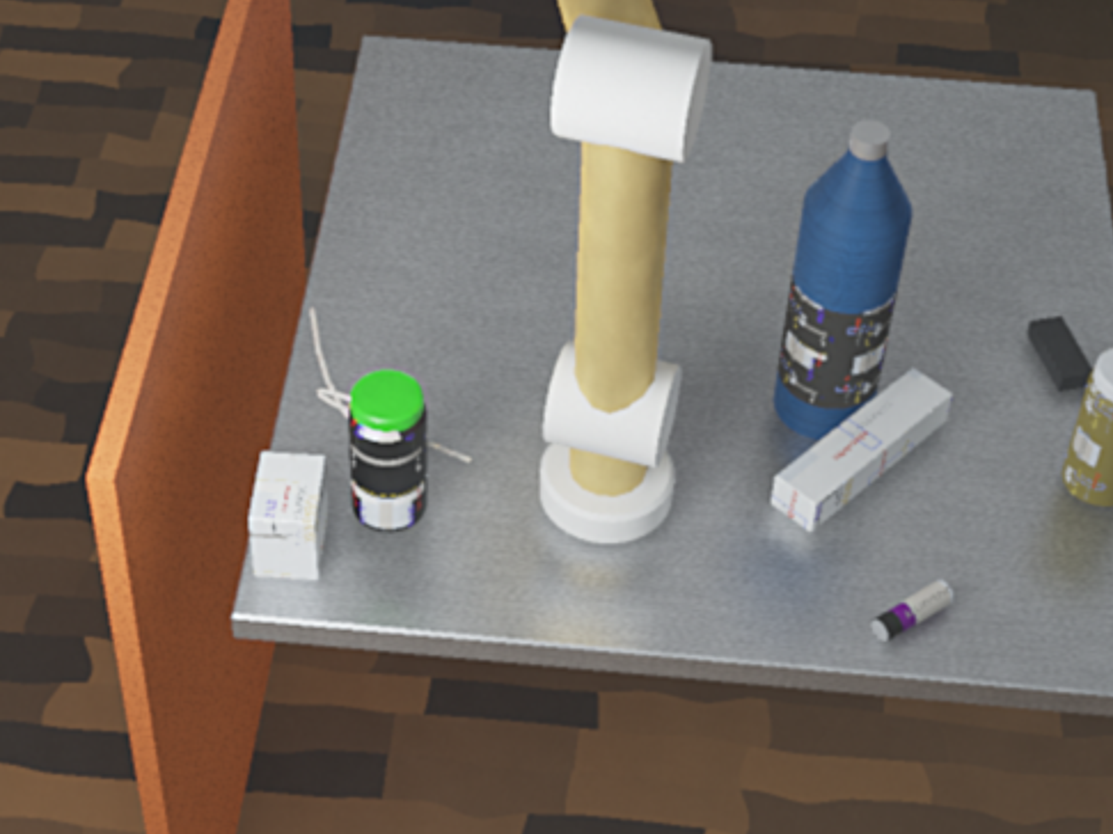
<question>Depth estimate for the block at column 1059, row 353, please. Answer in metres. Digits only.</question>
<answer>2.02</answer>
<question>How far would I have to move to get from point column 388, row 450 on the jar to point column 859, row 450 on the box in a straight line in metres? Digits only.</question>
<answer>0.41</answer>
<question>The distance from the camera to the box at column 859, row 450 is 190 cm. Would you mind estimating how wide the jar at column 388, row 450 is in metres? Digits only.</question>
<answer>0.06</answer>
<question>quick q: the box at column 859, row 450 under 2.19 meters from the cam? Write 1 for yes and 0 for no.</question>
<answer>1</answer>
